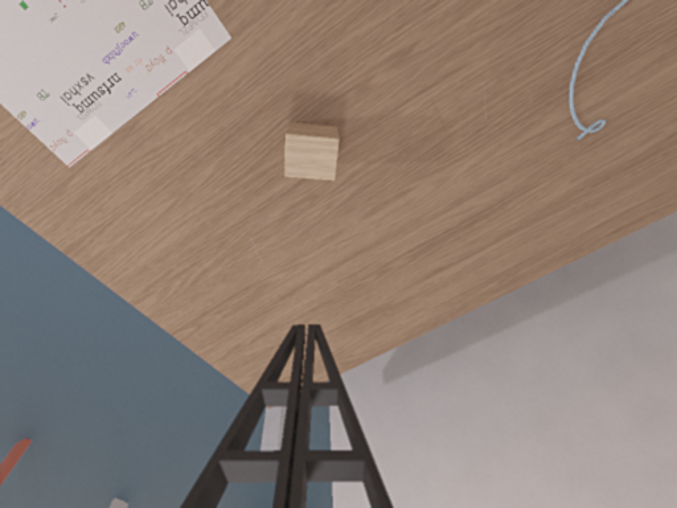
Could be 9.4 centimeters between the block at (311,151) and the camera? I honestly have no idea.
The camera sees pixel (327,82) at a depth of 32.4 centimeters.
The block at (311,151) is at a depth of 30.9 centimeters.
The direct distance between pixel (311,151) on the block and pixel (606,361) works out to 54.5 centimeters.
